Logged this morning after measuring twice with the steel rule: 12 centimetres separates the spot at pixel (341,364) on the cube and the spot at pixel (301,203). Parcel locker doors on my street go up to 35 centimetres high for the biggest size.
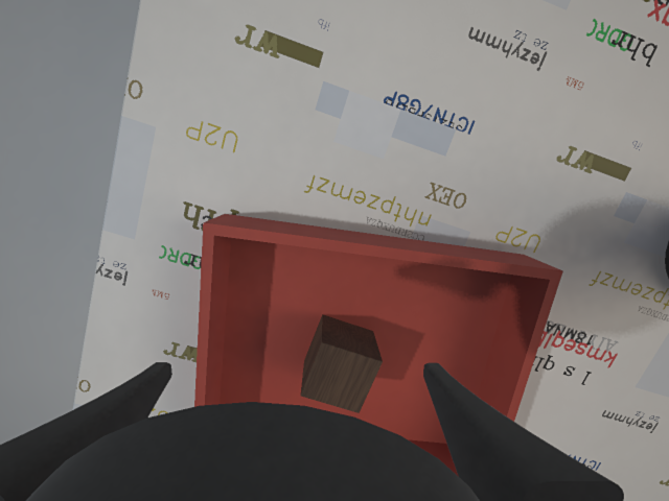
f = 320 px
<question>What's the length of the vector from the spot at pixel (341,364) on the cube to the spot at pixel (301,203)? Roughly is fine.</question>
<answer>12 centimetres.</answer>
